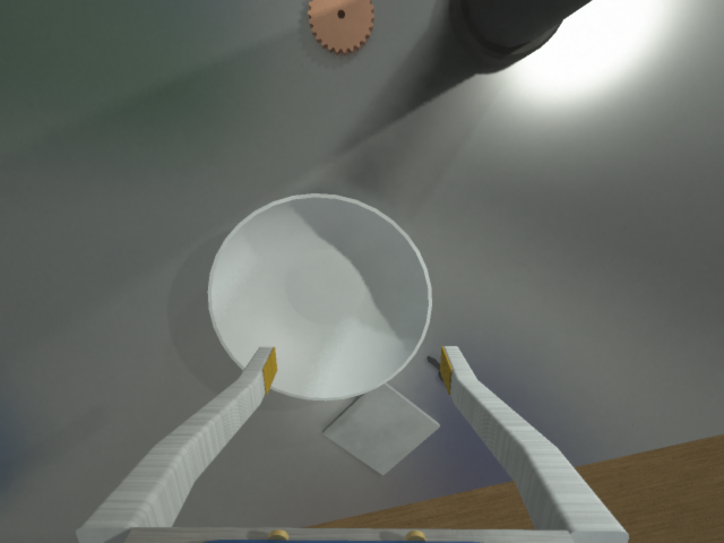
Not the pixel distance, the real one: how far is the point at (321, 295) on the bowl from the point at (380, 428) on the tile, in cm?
approximately 17.5 cm

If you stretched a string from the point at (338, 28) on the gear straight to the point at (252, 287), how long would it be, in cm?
approximately 23.3 cm

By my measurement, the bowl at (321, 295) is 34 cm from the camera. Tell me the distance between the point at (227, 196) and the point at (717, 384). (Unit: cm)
approximately 56.5 cm

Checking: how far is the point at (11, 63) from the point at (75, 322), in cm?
approximately 23.3 cm

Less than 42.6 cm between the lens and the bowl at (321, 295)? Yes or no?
yes

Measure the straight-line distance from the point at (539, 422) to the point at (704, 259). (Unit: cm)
approximately 23.8 cm

